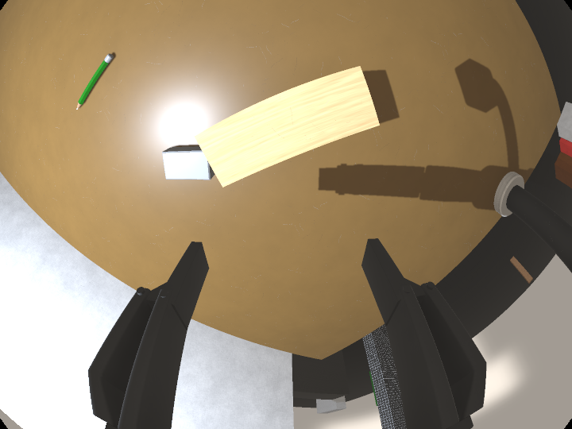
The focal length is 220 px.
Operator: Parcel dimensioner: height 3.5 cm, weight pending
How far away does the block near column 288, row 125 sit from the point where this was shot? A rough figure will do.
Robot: 17 cm
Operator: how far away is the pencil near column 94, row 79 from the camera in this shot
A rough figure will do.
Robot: 17 cm
